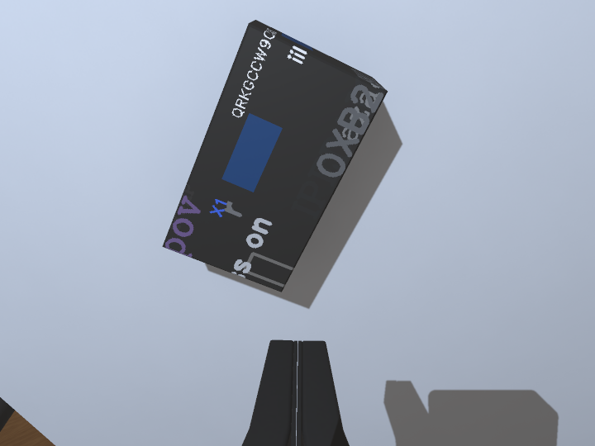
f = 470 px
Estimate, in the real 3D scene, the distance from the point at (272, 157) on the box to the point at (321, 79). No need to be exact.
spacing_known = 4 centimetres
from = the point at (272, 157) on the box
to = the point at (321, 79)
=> You said it's 4 centimetres.
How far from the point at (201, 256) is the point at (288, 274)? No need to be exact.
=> I get 4 centimetres.
